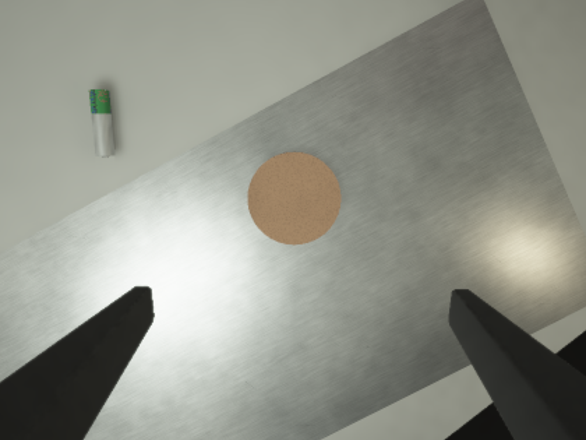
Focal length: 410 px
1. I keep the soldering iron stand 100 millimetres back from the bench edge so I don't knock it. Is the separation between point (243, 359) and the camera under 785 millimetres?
Yes.
